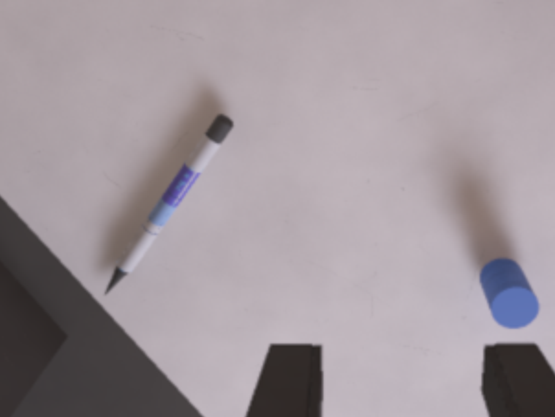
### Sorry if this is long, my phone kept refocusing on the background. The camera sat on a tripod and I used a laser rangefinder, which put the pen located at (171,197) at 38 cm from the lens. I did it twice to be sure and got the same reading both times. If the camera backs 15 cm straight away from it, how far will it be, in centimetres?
53 cm

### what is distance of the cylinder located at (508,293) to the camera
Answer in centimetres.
about 35.4 cm

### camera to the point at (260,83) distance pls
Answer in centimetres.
about 36 cm

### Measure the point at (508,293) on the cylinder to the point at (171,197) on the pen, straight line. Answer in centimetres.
about 19.5 cm

